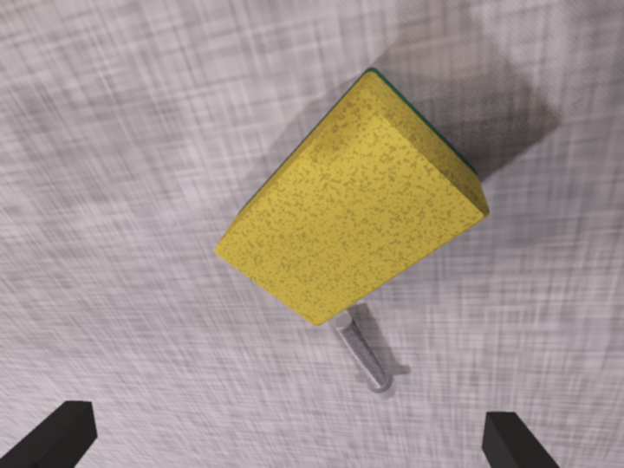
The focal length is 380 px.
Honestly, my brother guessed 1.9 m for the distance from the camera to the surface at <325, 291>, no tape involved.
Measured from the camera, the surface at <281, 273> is 0.146 m away.
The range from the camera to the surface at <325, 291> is 0.147 m.
